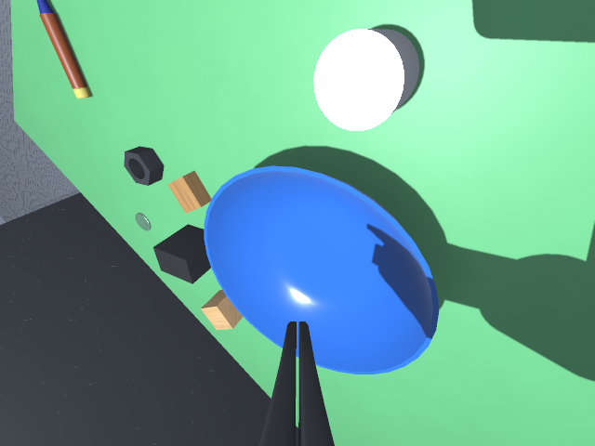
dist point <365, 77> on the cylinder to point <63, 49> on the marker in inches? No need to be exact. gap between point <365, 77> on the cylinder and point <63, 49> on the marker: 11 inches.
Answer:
11
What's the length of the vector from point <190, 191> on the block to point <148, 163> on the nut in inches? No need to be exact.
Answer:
2
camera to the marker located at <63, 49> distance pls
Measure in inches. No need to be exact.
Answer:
10
